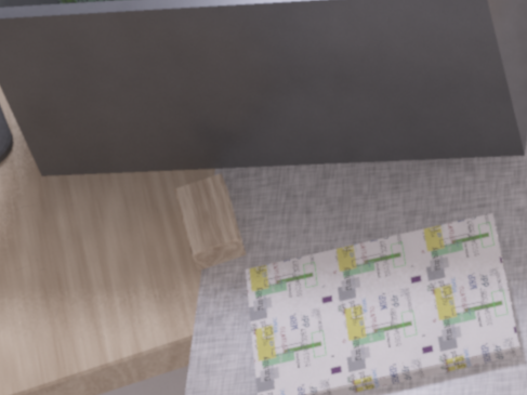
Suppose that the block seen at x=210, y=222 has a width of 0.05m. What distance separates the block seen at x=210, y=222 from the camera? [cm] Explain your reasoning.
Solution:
Real size ≈ 5.0 cm (as stated)
Edges: (185, 229), (234, 215)
Size in pixels = √((234 - 185)² + (229 - 215)²) = 51 px
Focal length ≈ 2340 px
Depth = focal length × real size / size in pixels = 2340 × 5.0 / 51 = 229.4 cm
